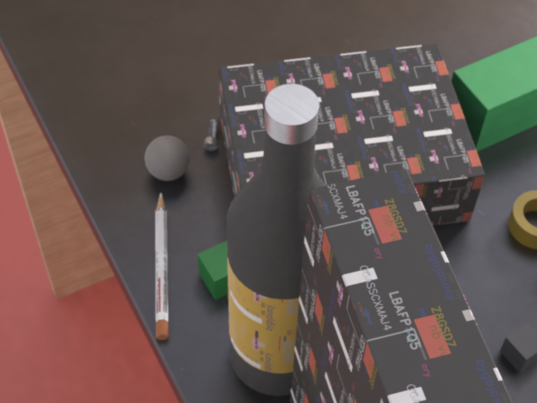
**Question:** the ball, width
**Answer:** About 1.5 inches

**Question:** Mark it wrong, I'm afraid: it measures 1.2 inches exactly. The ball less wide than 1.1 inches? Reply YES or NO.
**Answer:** NO

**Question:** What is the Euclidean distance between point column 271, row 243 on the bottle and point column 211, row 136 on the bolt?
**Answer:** About 9.7 inches

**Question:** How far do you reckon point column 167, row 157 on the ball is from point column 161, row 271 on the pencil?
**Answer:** About 3.2 inches

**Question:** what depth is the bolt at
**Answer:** About 28.5 inches

